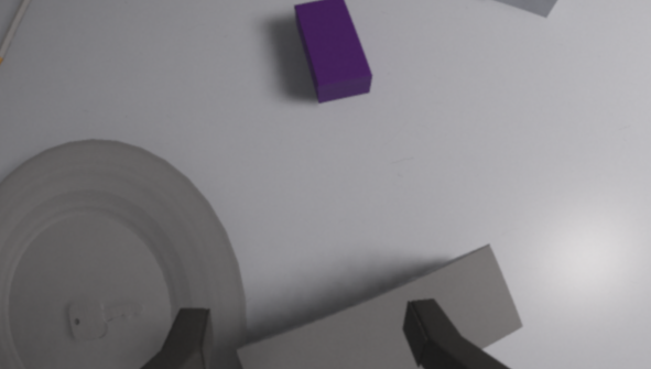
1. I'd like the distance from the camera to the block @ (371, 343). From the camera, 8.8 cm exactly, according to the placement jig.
8.8 cm
